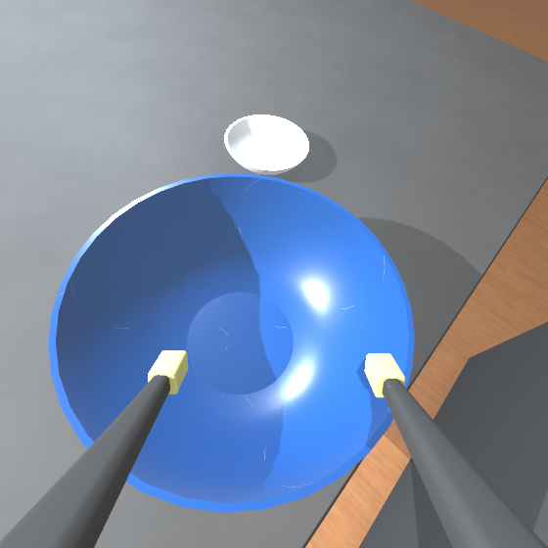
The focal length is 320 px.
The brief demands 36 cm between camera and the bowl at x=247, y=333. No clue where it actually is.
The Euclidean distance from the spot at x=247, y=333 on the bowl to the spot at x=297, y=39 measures 44.8 cm.
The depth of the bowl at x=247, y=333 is 22.8 cm.
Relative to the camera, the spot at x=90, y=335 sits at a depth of 17.4 cm.
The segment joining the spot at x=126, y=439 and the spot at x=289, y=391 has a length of 13.9 cm.
